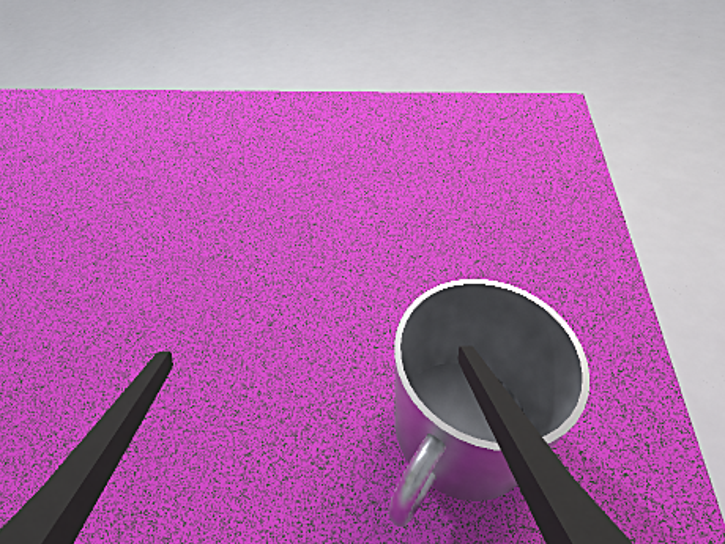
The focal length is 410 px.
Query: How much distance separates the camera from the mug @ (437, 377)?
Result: around 309 mm
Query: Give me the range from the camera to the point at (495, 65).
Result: around 2034 mm
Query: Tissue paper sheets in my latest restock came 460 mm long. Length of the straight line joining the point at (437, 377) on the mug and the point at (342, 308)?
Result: around 95 mm
